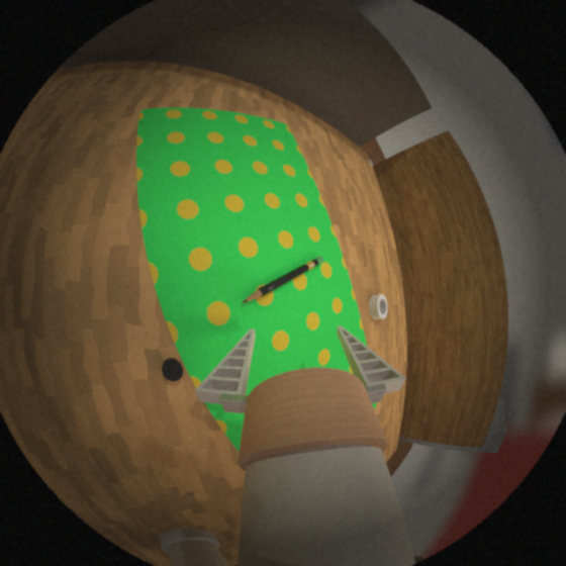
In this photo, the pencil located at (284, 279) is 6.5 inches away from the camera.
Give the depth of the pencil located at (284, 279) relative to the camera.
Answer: 6.5 inches
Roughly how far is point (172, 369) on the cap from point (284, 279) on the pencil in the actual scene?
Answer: 4.4 inches
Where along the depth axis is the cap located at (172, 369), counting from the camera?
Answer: 4 inches
